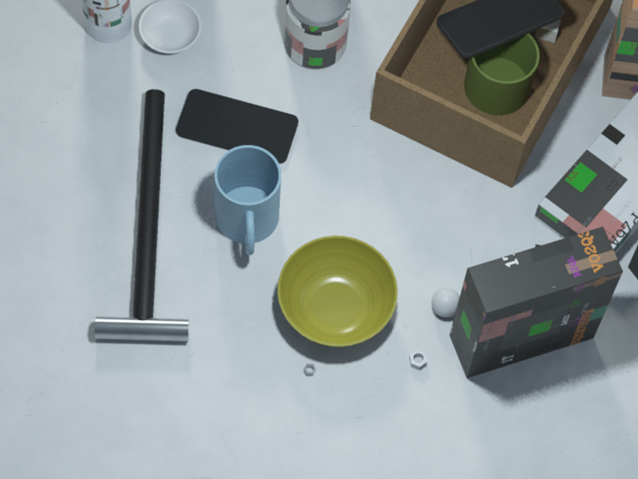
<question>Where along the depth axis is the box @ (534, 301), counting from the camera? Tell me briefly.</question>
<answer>223 cm, roughly.</answer>
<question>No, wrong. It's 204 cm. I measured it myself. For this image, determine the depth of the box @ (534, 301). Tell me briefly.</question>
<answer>204 cm from the camera.</answer>
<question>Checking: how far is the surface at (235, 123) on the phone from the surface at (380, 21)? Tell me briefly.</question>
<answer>It comes to 22 cm.</answer>
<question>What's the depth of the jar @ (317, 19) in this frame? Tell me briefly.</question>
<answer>That's 225 cm.</answer>
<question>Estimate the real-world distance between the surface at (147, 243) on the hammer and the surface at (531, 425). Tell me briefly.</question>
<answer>I get 47 cm.</answer>
